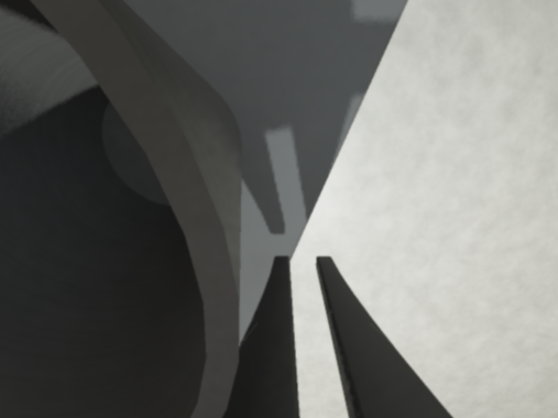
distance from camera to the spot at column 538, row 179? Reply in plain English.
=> The spot at column 538, row 179 is at a depth of 75.2 cm.
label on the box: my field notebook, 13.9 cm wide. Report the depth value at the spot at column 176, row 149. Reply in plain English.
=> The range from the camera to the spot at column 176, row 149 is 1.9 cm.
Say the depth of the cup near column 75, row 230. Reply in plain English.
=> The cup near column 75, row 230 is at a depth of 8.7 cm.
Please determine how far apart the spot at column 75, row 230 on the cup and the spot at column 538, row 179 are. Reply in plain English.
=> The segment joining the spot at column 75, row 230 on the cup and the spot at column 538, row 179 has a length of 104 cm.
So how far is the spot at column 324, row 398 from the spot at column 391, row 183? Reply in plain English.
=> The segment joining the spot at column 324, row 398 and the spot at column 391, row 183 has a length of 90.2 cm.
